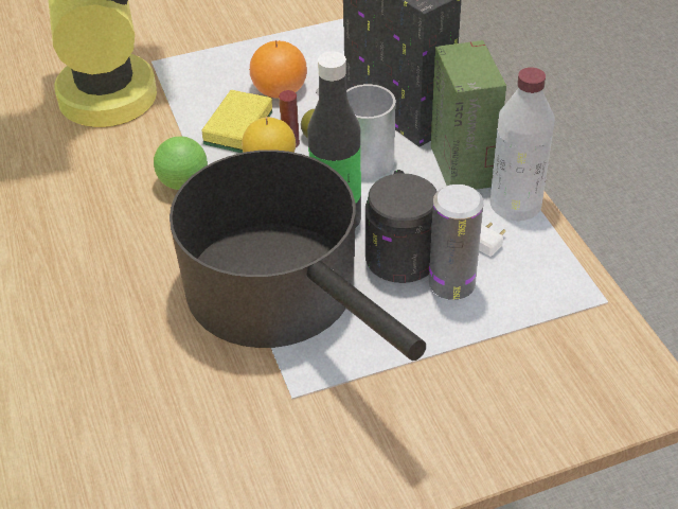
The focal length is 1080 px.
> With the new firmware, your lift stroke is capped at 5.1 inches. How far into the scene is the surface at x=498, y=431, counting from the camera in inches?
43.2 inches
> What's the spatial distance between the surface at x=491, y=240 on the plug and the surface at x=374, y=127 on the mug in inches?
7.8 inches
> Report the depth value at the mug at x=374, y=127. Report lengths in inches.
51.6 inches
